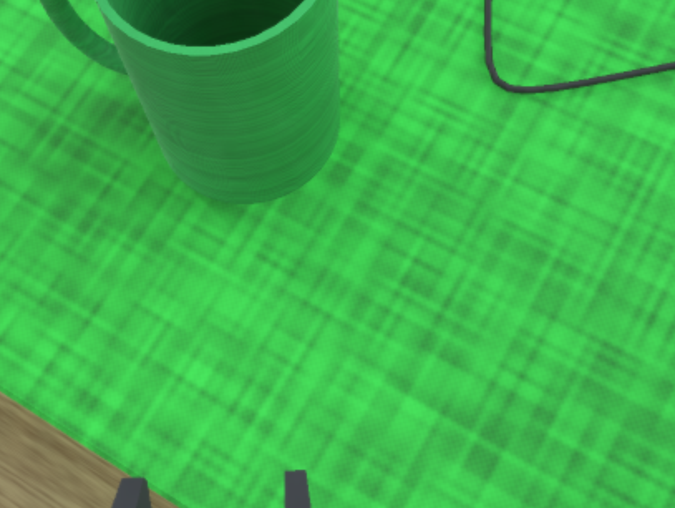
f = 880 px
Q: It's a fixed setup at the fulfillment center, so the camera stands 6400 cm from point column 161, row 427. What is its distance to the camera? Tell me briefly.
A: 6400 cm can't be right. It looks like about 33.4 cm.
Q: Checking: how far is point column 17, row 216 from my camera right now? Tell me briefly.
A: Close to 36.5 cm.
